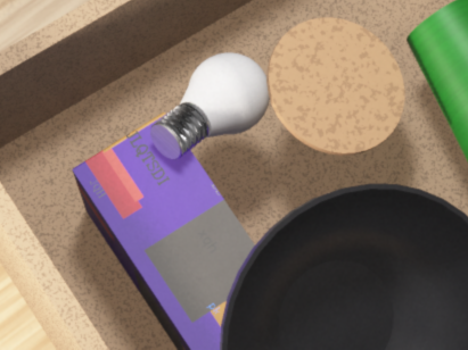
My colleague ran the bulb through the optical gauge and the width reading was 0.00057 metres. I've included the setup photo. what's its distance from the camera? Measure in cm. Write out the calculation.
0.00057 metres can't be right, so I'll go by the picture.
Physical size ≈ 4.0 cm
Endpoints: (194, 72), (219, 134)
Apparent size = sqrt((219 - 194)^2 + (134 - 72)^2) = 67 px
Focal length ≈ 2460 px
Distance from the camera = focal length * physical size / apparent size = 2460 * 4.0 / 67 = 146.9 cm
